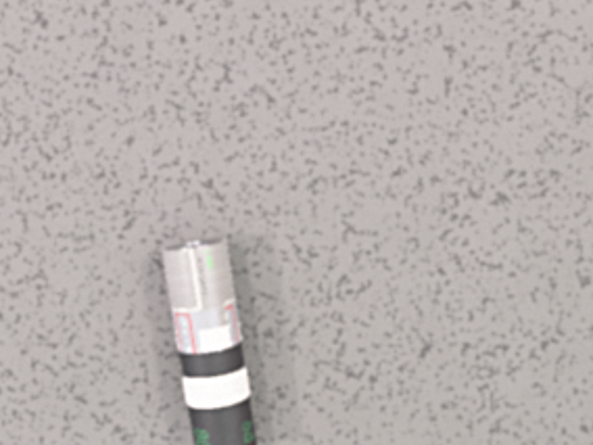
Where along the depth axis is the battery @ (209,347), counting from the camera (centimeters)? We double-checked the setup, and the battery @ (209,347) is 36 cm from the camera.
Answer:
36 cm
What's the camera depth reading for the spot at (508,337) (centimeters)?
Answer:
~39.8 cm
